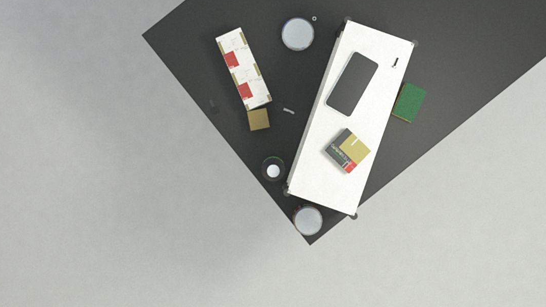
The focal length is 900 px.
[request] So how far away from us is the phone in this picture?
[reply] 2.1 m
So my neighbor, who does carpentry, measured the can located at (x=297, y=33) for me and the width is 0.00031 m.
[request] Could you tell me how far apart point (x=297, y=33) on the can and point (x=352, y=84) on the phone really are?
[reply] 0.34 m
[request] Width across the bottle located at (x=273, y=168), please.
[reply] 0.06 m
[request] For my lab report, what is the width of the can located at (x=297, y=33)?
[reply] That 0.00031 m doesn't fit this picture. I'd estimate 0.08 m.
